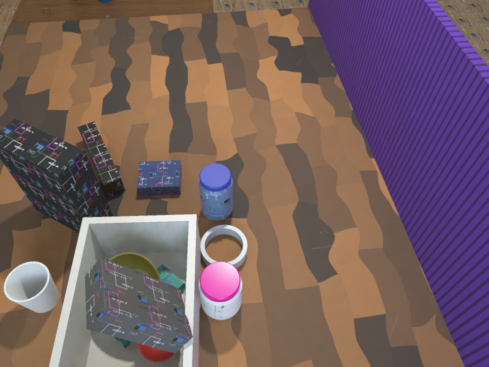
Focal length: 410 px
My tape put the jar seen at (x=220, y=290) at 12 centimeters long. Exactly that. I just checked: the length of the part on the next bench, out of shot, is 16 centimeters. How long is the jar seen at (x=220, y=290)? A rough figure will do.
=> 12 centimeters
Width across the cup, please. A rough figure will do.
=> 10 centimeters
